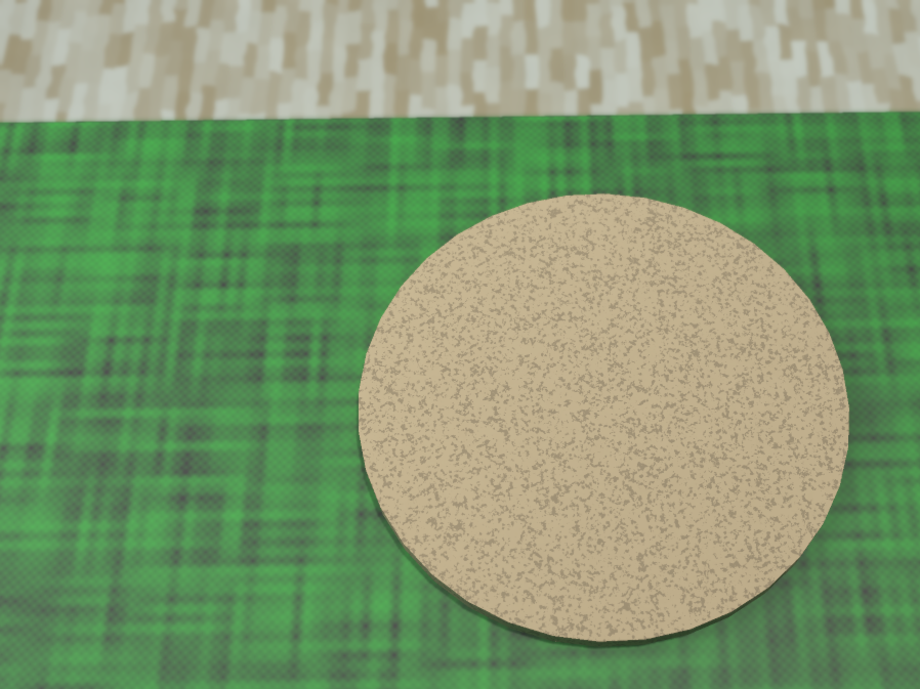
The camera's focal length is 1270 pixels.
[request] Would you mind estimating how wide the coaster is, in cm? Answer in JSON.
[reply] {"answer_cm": 9}
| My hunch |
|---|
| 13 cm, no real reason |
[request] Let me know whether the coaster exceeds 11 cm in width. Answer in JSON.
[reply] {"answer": false}
